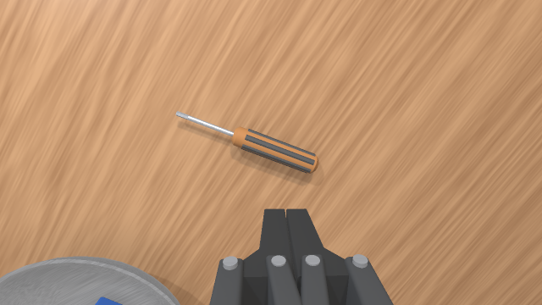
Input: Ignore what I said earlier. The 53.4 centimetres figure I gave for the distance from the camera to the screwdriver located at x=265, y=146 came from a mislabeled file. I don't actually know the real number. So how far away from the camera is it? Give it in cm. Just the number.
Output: 22.3
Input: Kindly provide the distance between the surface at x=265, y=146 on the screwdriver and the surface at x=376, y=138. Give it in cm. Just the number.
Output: 10.1
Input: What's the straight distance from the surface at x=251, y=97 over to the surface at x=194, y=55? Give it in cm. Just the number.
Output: 5.7
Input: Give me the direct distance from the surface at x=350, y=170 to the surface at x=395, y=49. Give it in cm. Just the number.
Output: 10.9
